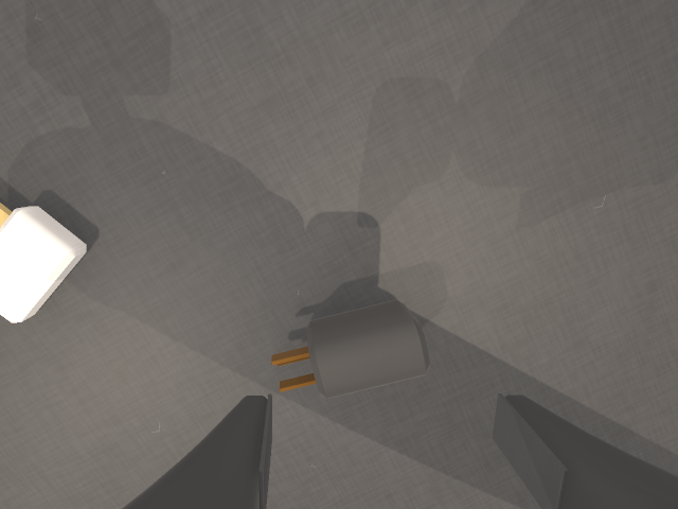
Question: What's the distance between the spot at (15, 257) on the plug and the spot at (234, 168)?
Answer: 9.7 cm

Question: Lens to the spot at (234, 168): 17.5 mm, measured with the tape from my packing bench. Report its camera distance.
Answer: Roughly 17.5 cm. The 17.5 mm figure must have the wrong number or unit.

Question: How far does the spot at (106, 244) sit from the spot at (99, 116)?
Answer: 5.5 cm

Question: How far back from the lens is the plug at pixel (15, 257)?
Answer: 15.8 cm

